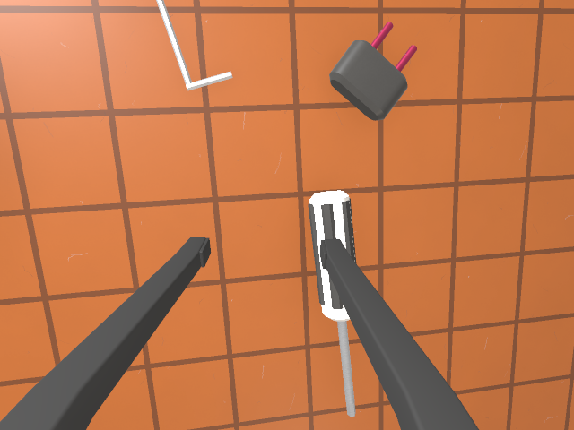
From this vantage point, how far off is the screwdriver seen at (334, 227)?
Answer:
159 mm.
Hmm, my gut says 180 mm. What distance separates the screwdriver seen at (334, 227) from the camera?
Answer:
159 mm.
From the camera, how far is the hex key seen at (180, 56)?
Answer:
157 mm.
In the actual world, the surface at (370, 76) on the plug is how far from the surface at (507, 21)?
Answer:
103 mm.
